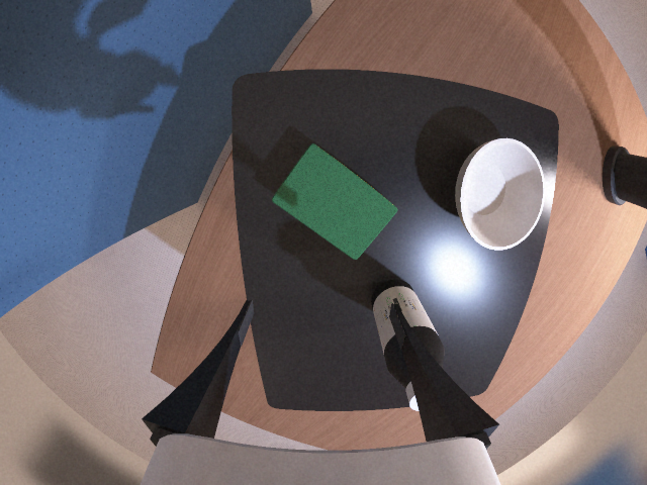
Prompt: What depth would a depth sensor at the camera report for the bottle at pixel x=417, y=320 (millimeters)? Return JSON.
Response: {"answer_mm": 198}

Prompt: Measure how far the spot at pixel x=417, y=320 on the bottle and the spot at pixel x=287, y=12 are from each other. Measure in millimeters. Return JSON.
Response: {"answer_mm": 906}

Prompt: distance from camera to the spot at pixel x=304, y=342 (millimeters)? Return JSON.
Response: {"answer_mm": 299}

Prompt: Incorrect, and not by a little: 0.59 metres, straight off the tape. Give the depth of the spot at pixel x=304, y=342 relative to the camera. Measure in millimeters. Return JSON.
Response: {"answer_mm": 590}

